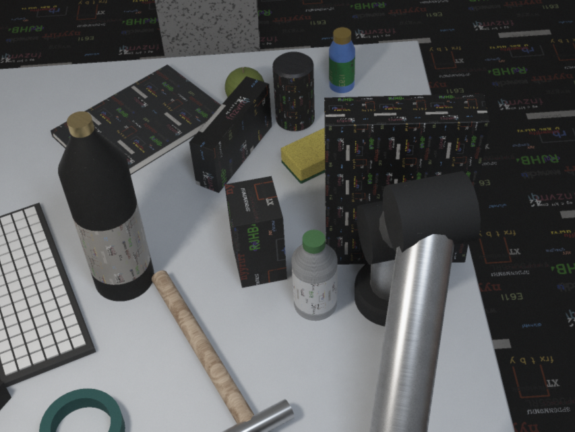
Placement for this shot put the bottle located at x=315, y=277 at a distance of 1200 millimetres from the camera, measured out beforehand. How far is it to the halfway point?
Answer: 600 millimetres
